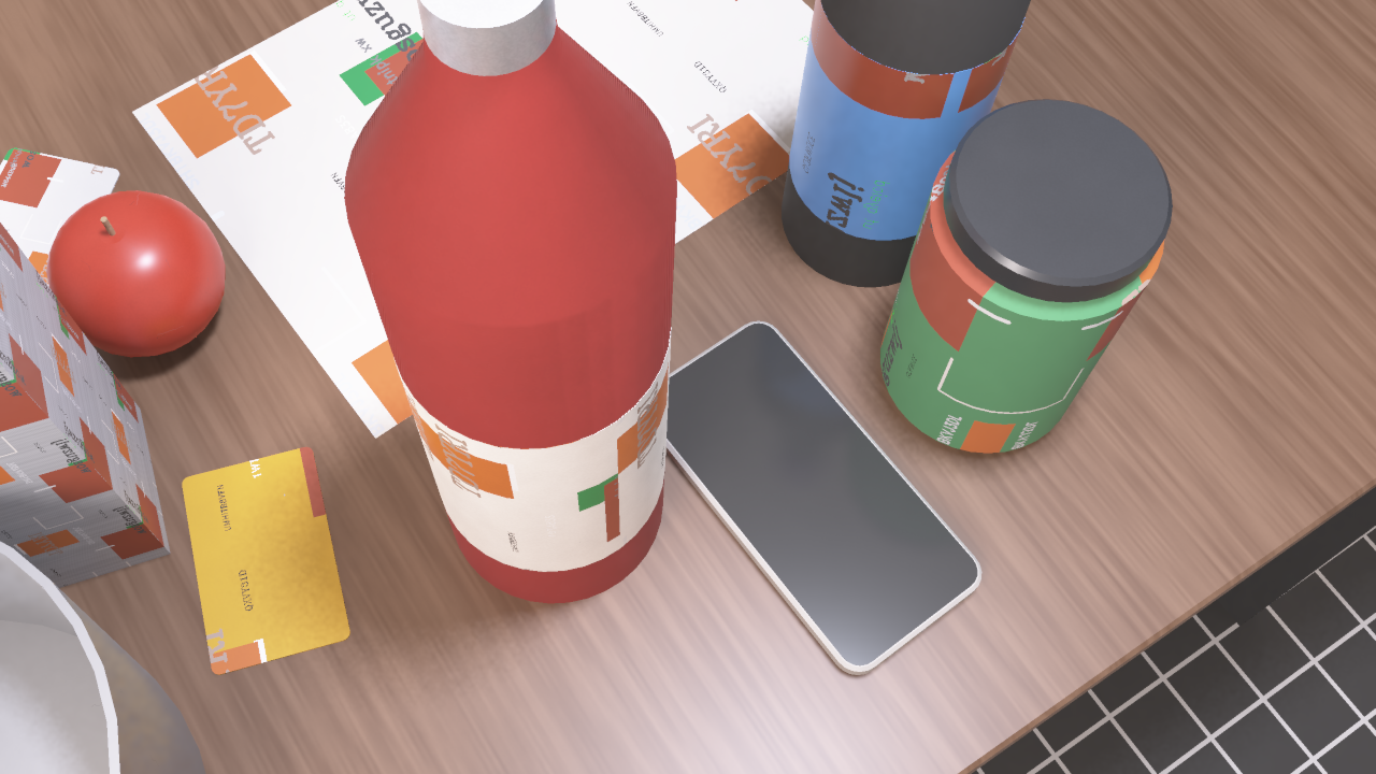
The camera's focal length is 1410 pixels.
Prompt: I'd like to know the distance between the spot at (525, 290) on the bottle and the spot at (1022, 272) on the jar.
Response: 0.198 m.

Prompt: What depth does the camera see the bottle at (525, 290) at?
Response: 0.35 m.

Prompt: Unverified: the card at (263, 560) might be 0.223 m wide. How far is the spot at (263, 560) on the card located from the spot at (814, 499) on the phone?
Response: 0.224 m.

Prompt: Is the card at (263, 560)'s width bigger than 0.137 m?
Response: No.

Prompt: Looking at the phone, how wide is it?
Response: 0.073 m.

